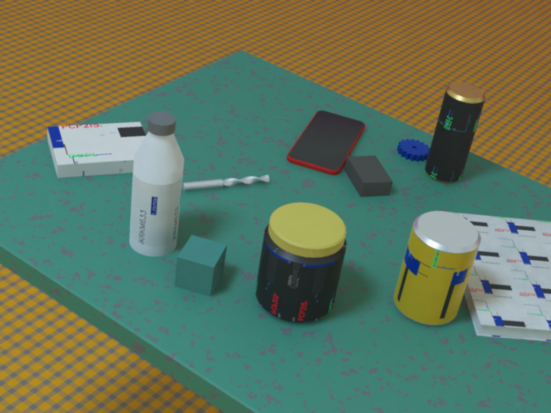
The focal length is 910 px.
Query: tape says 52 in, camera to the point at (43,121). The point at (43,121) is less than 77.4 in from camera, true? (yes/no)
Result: Yes.
